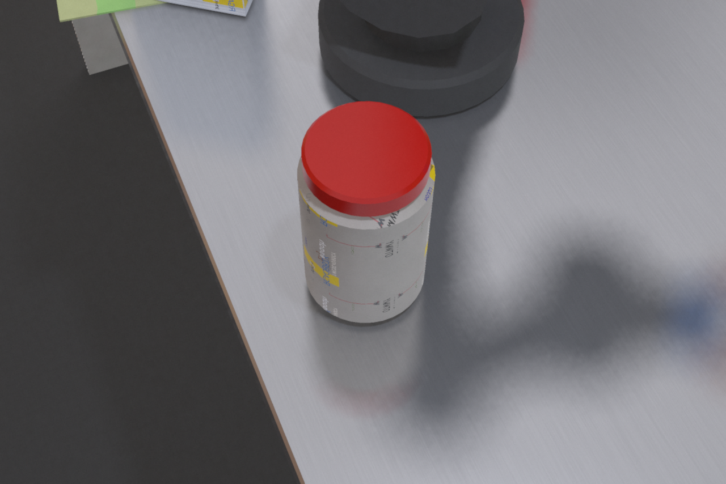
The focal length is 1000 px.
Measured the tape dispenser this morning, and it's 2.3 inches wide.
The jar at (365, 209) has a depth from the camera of 19.5 inches.
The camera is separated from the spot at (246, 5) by 28.5 inches.
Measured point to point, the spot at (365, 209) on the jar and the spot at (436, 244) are 5.4 inches apart.
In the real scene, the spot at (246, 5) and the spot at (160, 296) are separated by 30.7 inches, point to point.
